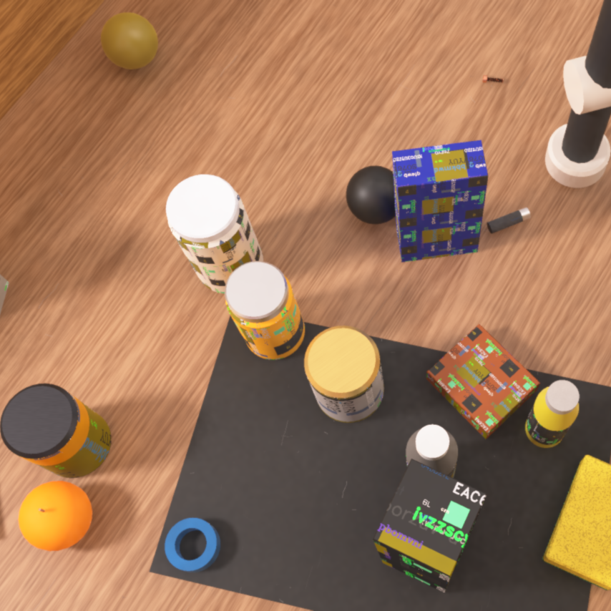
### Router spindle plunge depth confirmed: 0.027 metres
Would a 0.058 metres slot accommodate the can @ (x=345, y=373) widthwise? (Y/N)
N.

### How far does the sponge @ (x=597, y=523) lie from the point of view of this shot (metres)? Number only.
0.912

